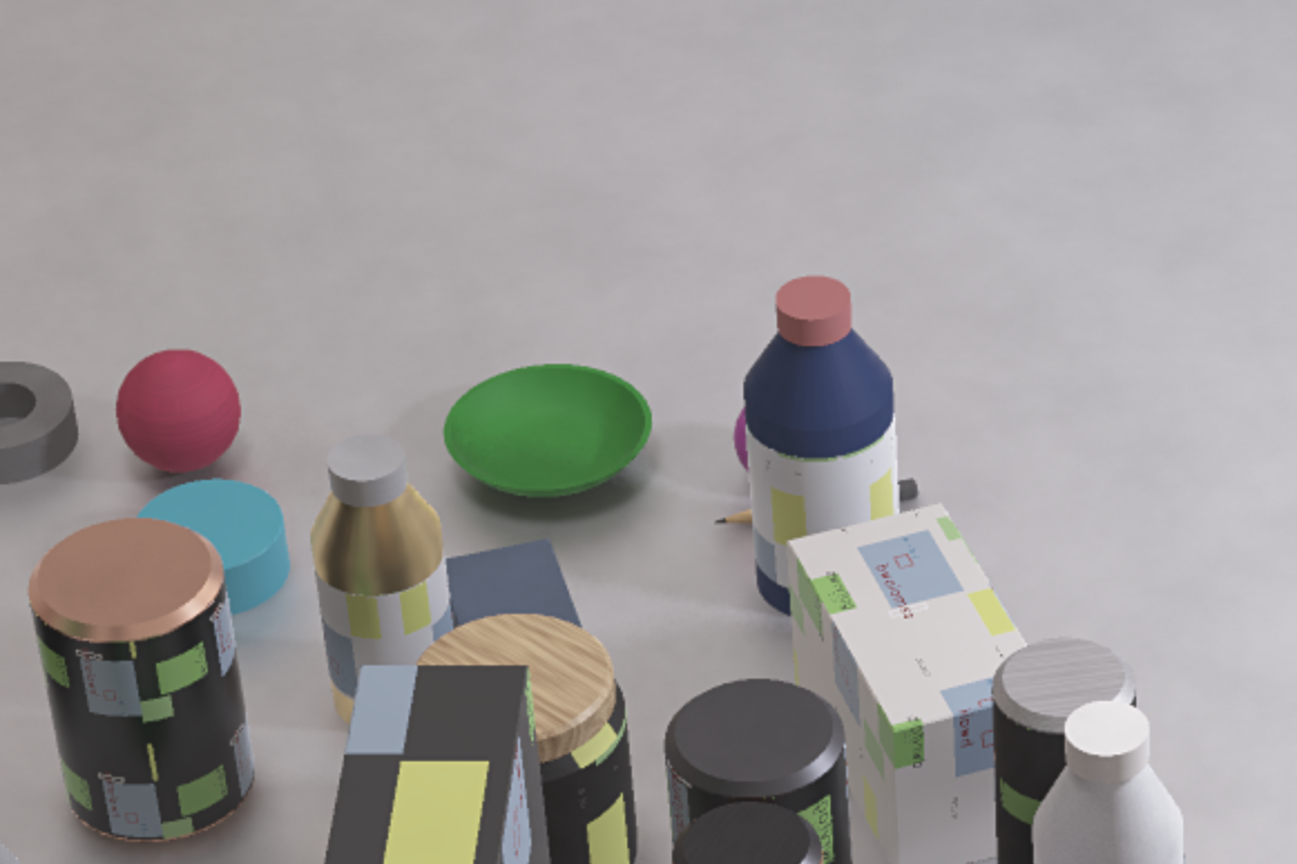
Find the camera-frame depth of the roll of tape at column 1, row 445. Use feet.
Estimated at 7.2 feet.
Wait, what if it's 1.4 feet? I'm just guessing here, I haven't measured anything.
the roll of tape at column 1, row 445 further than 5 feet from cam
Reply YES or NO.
YES
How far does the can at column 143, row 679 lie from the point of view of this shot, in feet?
6.4 feet.
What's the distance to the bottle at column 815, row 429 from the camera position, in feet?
Roughly 6.7 feet from the viewpoint.
